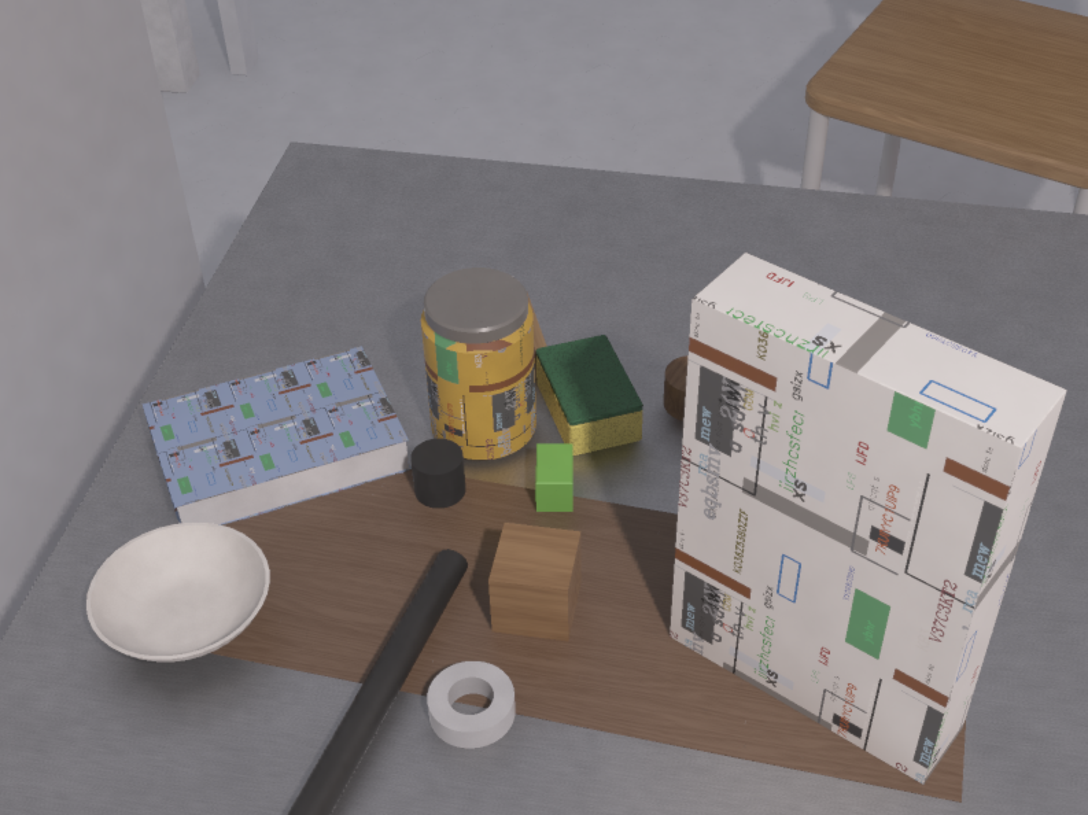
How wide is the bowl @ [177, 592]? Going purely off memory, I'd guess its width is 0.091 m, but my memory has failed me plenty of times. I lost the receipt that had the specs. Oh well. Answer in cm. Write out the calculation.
Depth ≈ 105.4 cm
Edges: (88, 592), (266, 592)
Size in the image = 266 − 88 = 178 px
Focal length ≈ 1440 px
Physical size = depth × size in the image ÷ focal length = 105.4 × 178 ÷ 1440 = 13.0 cm
